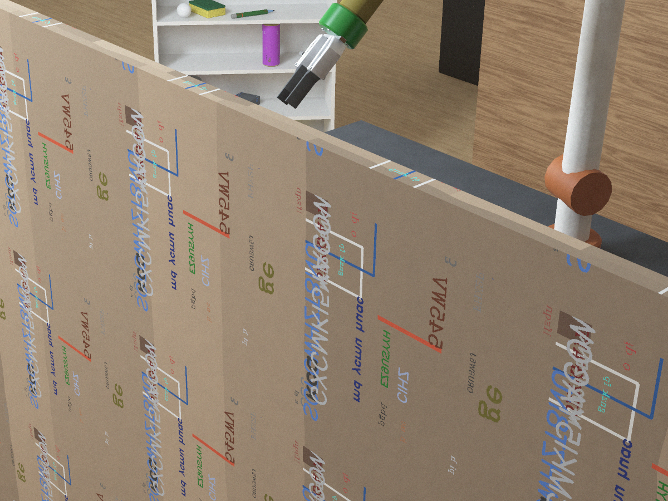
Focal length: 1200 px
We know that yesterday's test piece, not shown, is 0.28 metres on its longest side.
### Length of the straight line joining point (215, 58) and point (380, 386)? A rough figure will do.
2.96 metres

